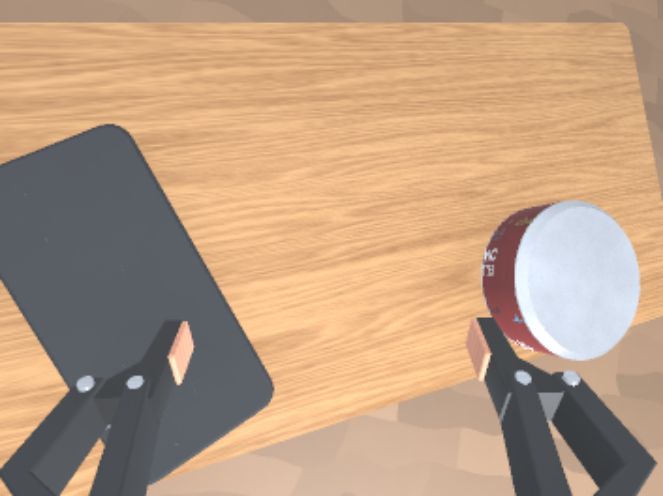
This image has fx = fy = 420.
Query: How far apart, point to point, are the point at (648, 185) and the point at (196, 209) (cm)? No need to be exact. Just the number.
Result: 30
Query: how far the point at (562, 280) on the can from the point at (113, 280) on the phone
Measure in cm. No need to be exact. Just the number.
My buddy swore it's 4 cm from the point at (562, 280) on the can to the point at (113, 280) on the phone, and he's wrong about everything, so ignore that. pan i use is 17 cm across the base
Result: 21
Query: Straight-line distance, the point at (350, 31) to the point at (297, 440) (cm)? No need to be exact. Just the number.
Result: 21
